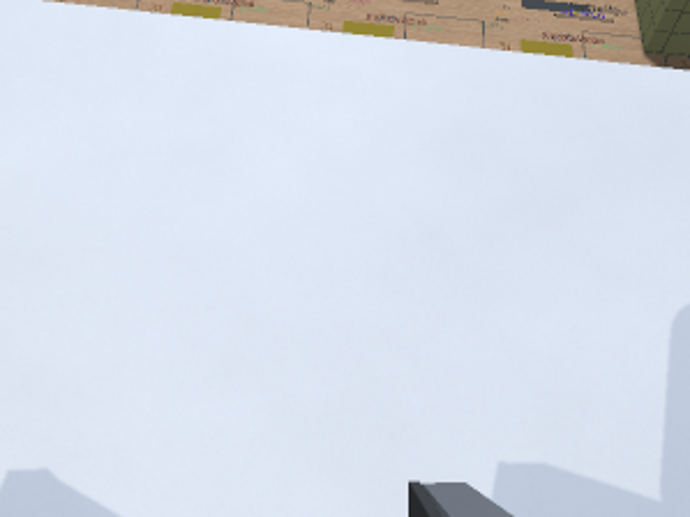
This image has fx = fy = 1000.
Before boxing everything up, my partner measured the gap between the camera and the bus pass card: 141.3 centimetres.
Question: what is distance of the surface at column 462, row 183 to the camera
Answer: About 22.9 centimetres

